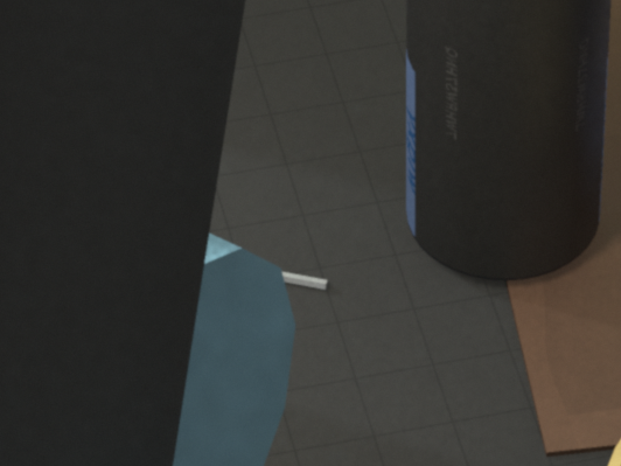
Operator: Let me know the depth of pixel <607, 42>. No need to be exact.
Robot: approximately 94 cm
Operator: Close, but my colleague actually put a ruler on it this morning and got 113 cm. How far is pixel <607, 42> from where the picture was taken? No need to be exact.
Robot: 113 cm
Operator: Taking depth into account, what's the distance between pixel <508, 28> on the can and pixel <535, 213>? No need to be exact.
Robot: approximately 8 cm
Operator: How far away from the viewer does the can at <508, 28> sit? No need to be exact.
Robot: approximately 109 cm
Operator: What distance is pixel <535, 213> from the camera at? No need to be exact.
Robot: approximately 115 cm
